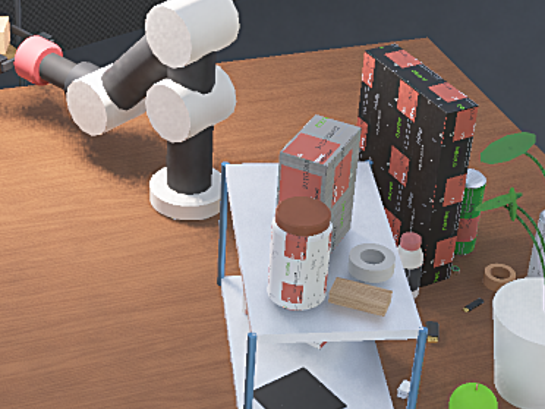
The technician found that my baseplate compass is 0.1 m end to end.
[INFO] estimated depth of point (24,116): 2.32 m
